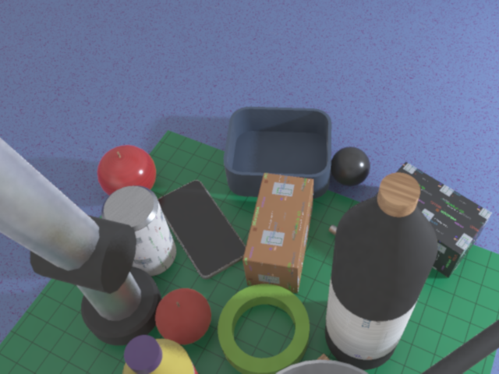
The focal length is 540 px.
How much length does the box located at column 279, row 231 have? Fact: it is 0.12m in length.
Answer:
0.12m.
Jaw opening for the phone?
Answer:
0.06m wide.
